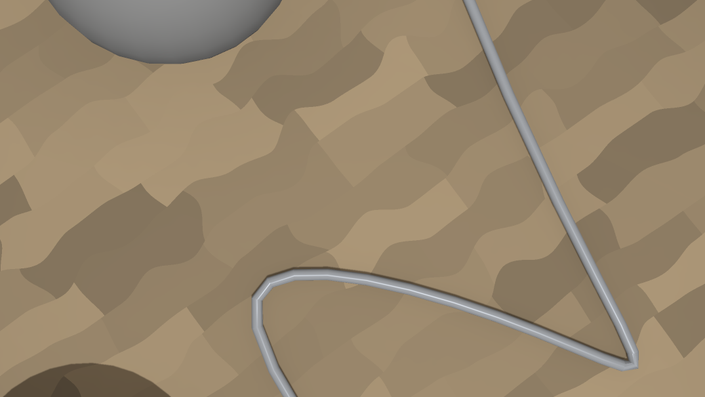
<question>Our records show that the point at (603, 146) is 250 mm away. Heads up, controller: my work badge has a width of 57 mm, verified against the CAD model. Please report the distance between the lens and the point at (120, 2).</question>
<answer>194 mm</answer>
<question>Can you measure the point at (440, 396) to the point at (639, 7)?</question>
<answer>124 mm</answer>
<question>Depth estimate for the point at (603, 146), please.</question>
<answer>250 mm</answer>
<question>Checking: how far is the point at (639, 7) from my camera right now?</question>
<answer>253 mm</answer>
